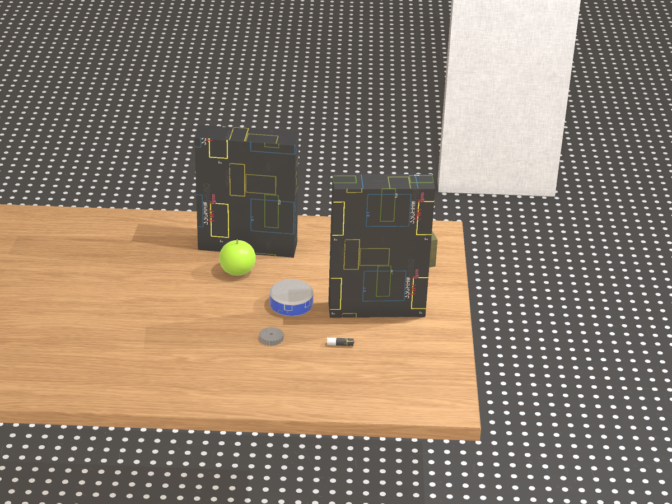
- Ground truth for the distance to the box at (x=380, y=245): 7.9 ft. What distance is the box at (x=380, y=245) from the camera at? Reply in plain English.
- The distance from the camera to the box at (x=380, y=245) is 7.9 ft.
